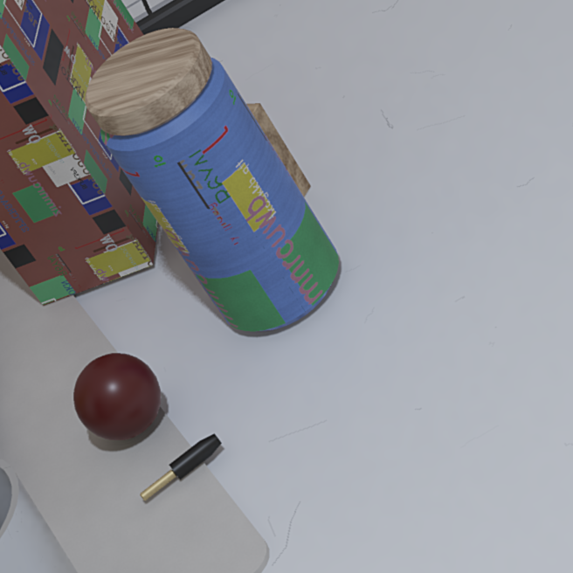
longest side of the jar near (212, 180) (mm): 148
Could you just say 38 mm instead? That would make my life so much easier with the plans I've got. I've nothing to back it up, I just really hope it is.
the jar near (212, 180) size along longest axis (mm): 148
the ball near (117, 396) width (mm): 39
